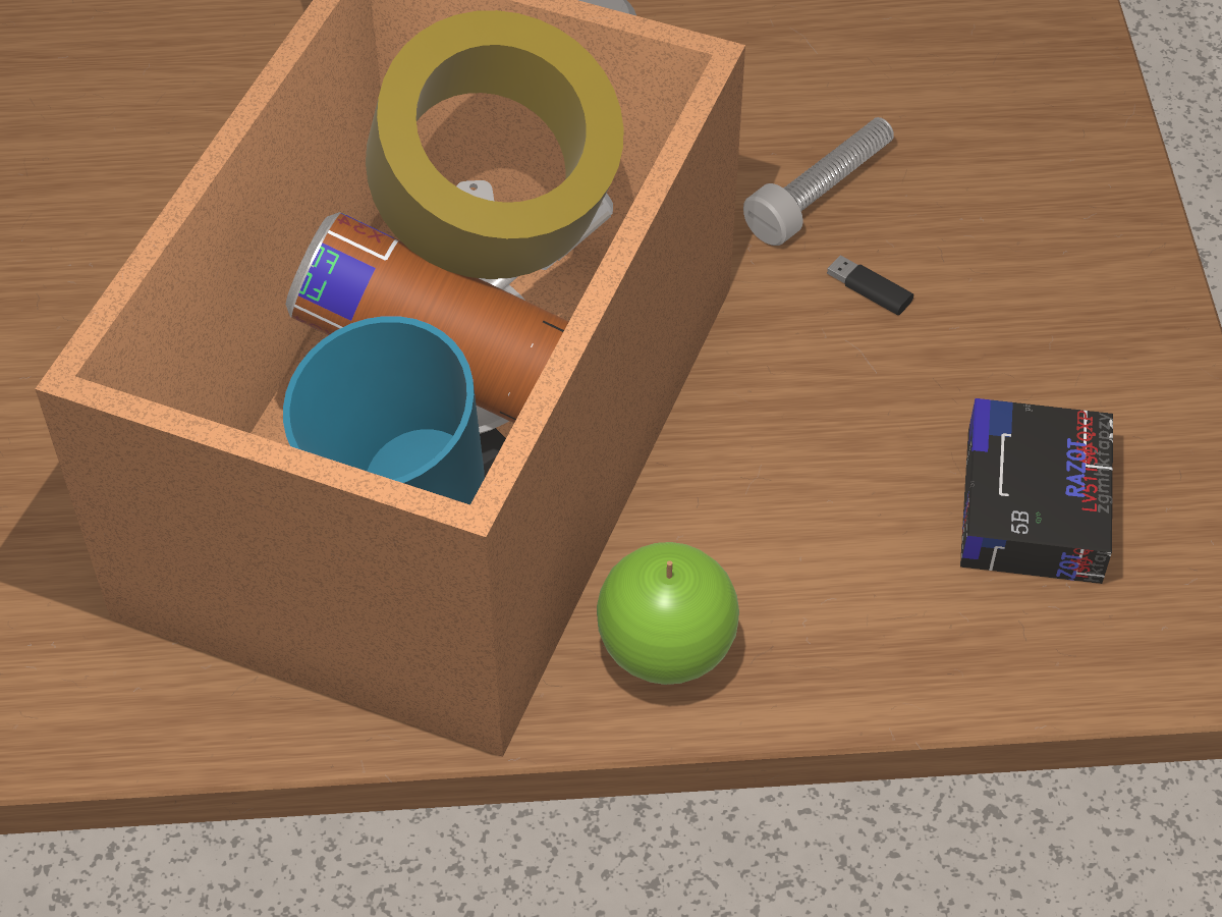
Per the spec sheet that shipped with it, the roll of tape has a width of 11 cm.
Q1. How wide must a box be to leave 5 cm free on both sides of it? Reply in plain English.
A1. That would be 21 cm.

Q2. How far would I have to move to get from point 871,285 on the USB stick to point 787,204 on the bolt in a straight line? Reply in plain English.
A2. The Euclidean distance from point 871,285 on the USB stick to point 787,204 on the bolt measures 6.3 cm.

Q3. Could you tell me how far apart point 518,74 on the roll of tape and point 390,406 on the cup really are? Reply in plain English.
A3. The 3D distance between point 518,74 on the roll of tape and point 390,406 on the cup comes to 16.6 cm.

